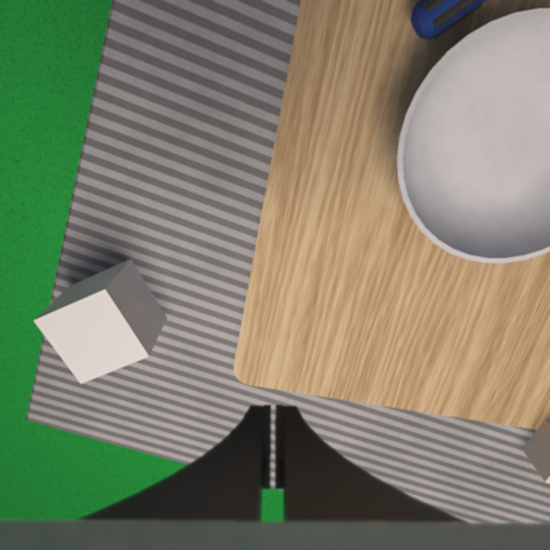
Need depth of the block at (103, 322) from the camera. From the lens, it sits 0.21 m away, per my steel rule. 0.21 m
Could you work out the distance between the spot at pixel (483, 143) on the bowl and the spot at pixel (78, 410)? approx. 0.279 m
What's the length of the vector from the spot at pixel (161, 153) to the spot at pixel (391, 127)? approx. 0.114 m
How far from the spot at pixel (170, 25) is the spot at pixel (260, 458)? approx. 0.194 m
